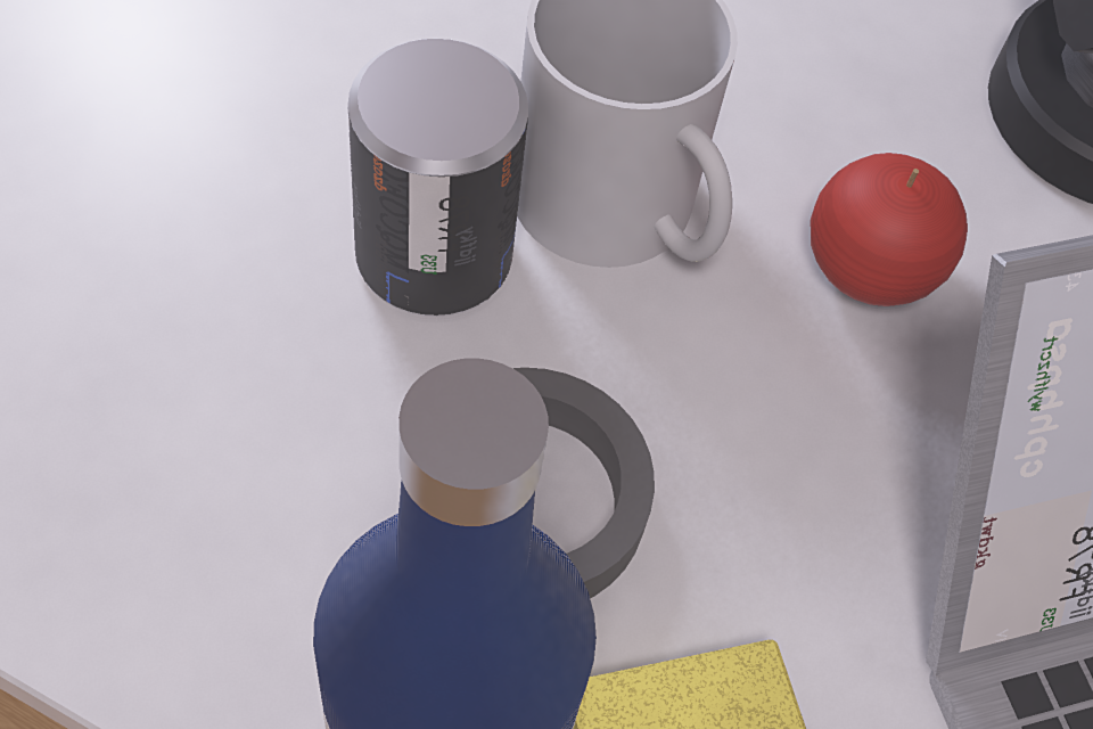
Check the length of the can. 12.5 centimetres
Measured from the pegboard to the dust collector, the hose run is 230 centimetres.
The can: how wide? 7 centimetres
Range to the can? 56.3 centimetres
